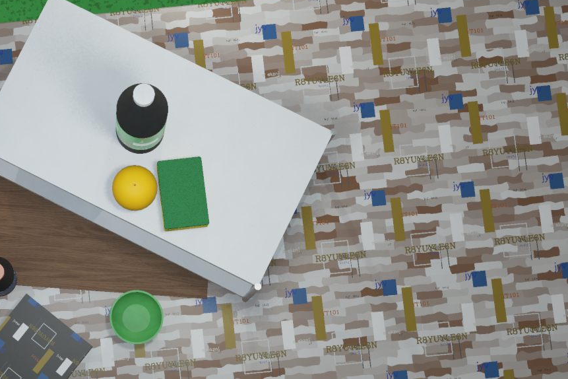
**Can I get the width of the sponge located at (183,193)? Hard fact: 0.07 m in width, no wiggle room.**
Based on your figure, 0.07 m.

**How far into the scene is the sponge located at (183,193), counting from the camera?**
2.78 m from the camera.

